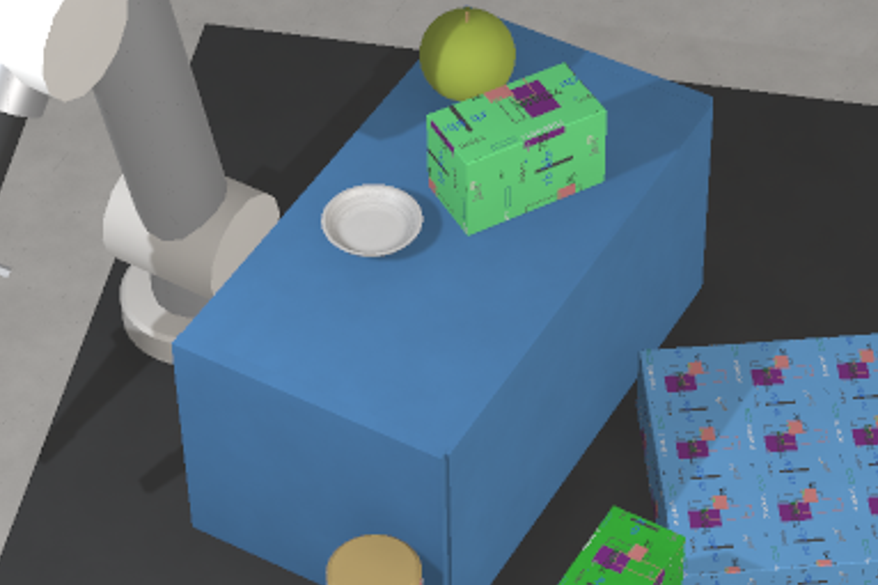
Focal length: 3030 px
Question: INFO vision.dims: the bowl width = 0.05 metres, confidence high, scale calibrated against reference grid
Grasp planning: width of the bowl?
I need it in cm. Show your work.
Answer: Real size = 5.0 cm (as stated)
There's nothing to calculate: the width is 5.0 cm.
